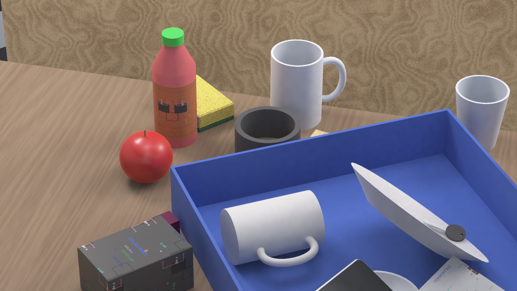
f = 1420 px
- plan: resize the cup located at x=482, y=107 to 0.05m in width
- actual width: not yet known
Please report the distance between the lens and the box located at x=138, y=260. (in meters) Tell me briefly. The camera is separated from the box located at x=138, y=260 by 1.7m.
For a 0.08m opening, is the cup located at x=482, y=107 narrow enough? yes
